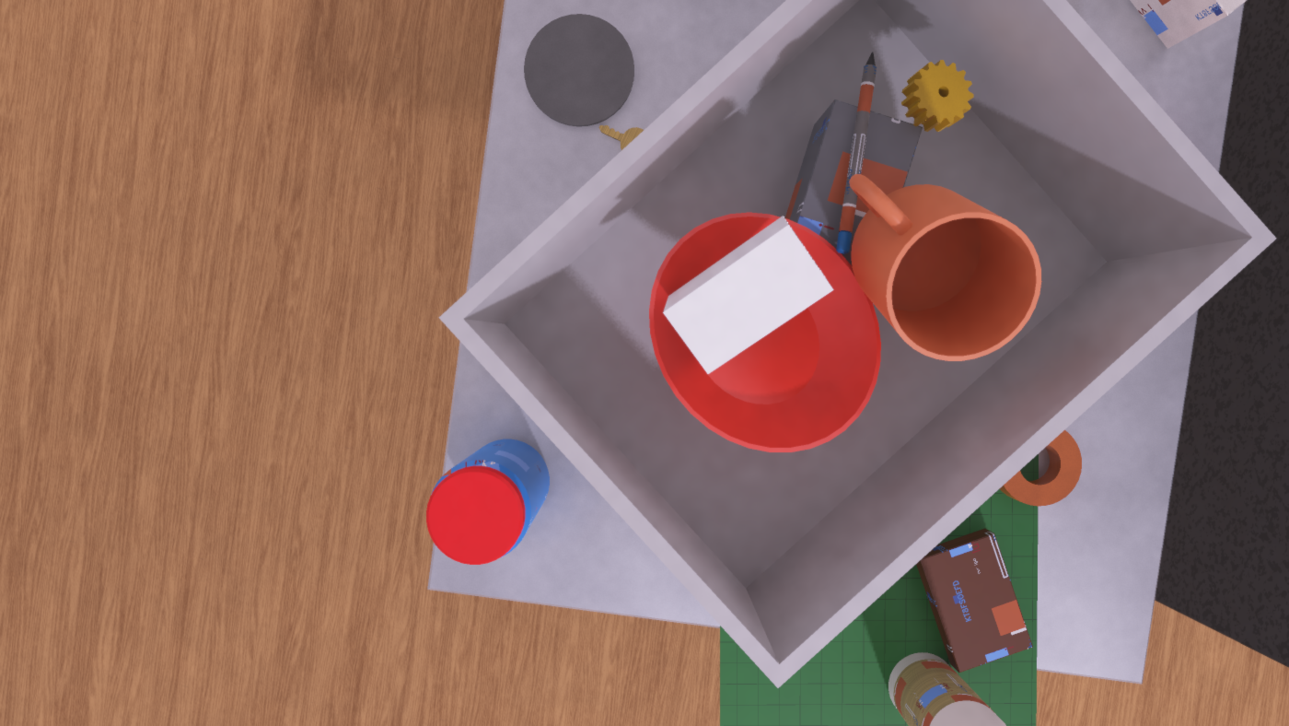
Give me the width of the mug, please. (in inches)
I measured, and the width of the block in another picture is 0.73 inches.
4.5

